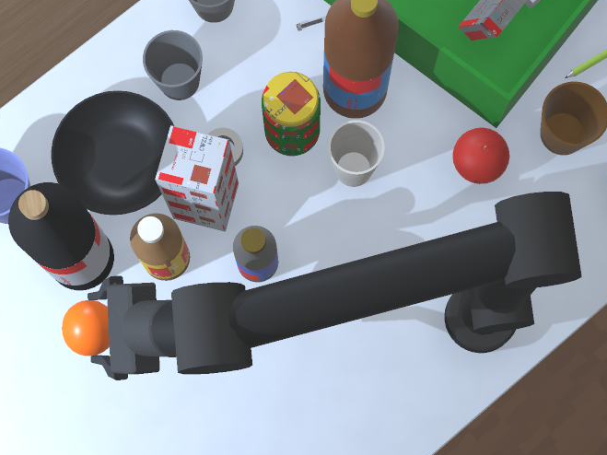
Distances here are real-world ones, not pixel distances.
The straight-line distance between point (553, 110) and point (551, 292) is 0.24 m.
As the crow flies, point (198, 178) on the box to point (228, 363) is 0.38 m.
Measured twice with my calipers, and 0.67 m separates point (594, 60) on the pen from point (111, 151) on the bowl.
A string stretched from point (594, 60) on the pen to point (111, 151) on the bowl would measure 0.67 m.
